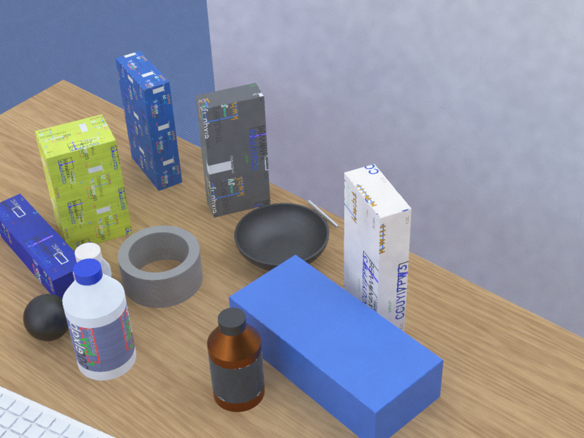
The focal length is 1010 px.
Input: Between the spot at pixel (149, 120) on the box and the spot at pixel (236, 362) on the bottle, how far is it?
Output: Just about 426 mm.
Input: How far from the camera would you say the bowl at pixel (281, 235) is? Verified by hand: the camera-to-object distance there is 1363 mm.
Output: The camera is 1363 mm from the bowl at pixel (281, 235).
